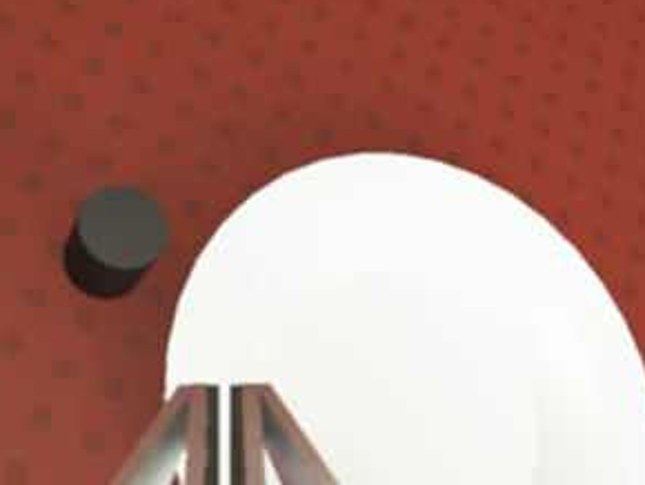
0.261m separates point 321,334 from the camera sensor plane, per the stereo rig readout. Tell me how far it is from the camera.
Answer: 0.261m
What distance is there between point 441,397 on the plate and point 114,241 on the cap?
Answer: roughly 0.101m
